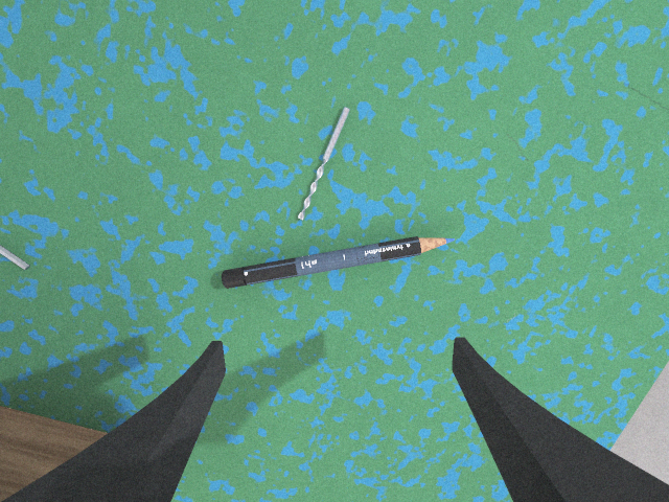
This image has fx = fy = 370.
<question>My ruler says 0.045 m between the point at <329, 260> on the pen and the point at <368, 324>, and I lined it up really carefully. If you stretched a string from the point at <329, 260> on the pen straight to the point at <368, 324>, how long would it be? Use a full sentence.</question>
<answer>The point at <329, 260> on the pen and the point at <368, 324> are 0.045 m apart.</answer>
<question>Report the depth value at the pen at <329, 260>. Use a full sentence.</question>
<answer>The camera depth at the pen at <329, 260> is 0.178 m.</answer>
